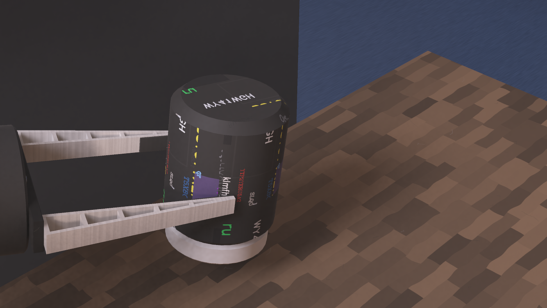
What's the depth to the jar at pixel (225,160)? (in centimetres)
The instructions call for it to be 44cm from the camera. 55.4
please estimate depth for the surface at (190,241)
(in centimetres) 59.4
